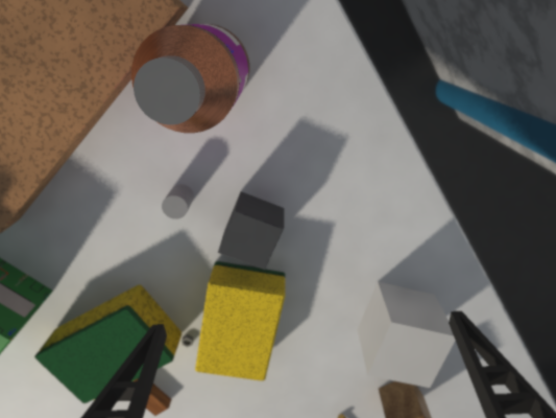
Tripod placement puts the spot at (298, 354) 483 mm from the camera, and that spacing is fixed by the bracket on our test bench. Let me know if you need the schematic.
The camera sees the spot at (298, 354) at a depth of 483 mm.
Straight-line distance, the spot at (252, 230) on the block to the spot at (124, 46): 175 mm.
